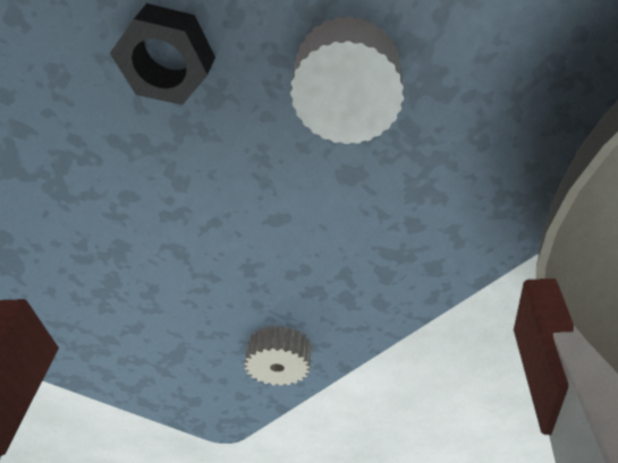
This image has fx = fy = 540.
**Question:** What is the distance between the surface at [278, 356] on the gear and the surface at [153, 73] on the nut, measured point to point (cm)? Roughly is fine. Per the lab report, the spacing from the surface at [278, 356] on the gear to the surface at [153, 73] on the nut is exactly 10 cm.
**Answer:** 10 cm

